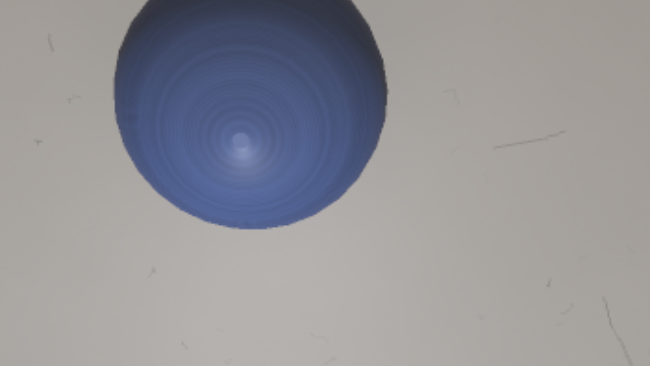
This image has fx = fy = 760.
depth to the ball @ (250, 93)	155 mm
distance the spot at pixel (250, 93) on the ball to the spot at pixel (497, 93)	95 mm
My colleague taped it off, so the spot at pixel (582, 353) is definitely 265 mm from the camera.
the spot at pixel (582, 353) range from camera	265 mm
